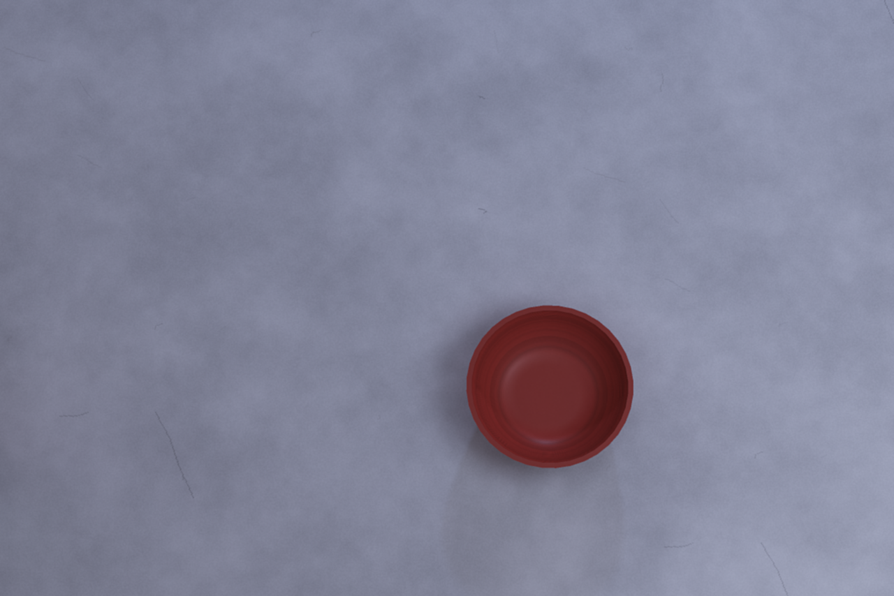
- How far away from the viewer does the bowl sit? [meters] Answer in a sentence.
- The bowl sits about 1.4 meters away.
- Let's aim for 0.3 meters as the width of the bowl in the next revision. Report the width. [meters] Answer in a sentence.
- I'd estimate 0.1 meters.
